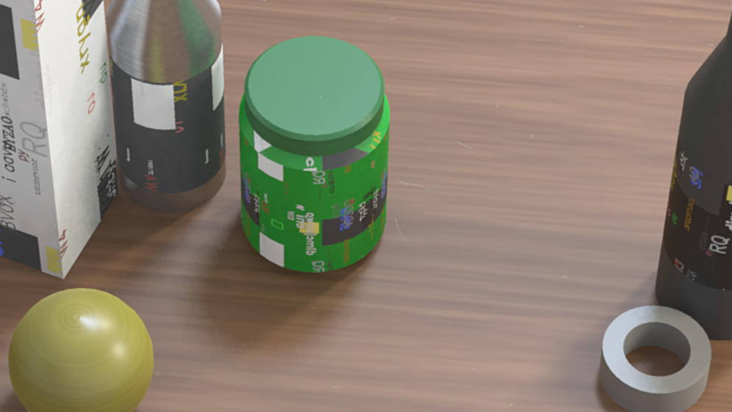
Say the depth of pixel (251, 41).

1.5 metres.

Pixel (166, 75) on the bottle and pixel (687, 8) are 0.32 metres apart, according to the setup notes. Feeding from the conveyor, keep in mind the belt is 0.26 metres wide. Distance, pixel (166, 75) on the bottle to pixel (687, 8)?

0.32 metres.

